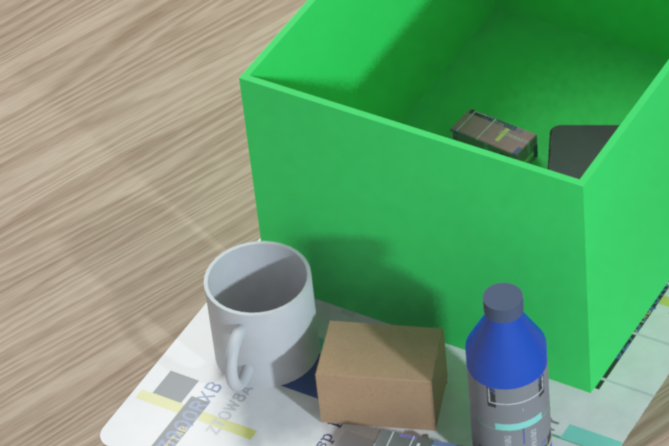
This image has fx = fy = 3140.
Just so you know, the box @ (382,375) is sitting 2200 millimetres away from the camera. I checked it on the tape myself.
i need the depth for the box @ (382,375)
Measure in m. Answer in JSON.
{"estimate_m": 2.2}
